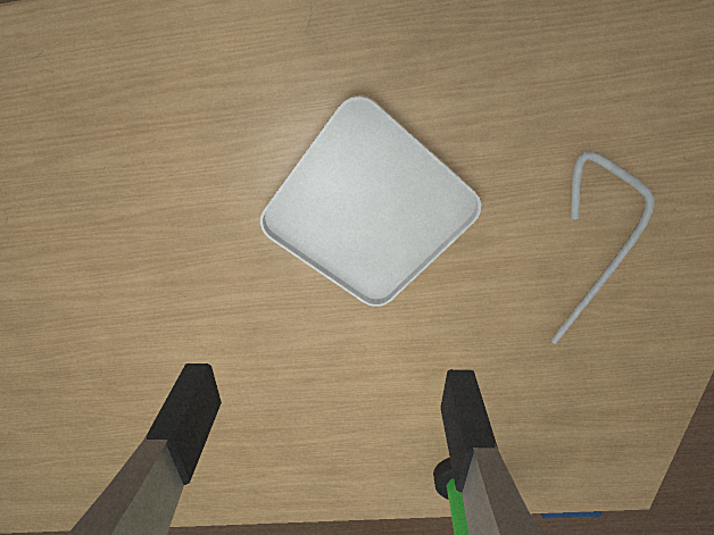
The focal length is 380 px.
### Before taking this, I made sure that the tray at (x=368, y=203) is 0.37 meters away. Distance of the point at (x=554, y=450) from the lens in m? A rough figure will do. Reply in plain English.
That's 0.56 meters.

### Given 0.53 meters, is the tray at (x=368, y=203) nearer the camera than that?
yes

